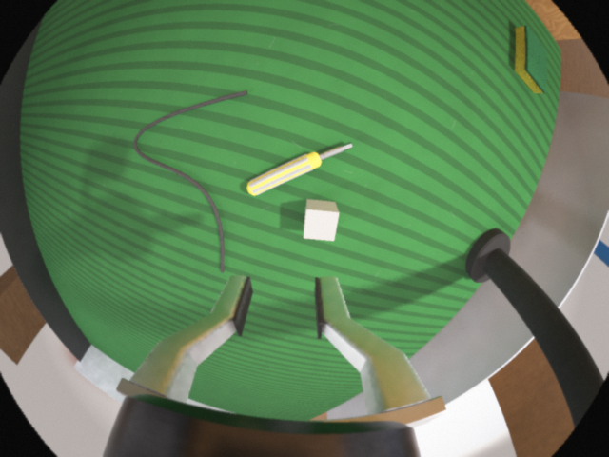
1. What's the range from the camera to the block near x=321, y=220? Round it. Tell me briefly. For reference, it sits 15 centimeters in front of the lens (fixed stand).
It's 15 centimeters away.
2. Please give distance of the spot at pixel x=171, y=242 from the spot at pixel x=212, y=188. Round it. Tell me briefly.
Straight line: 8 centimeters.
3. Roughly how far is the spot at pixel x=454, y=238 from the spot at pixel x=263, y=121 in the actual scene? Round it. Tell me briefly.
Straight line: 21 centimeters.
